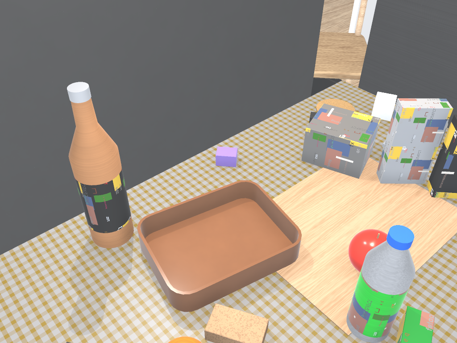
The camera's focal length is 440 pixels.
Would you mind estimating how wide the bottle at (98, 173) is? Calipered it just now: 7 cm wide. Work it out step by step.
Physical size = 7.0 cm, as given
No estimate is needed, so the answer is 7.0 cm.
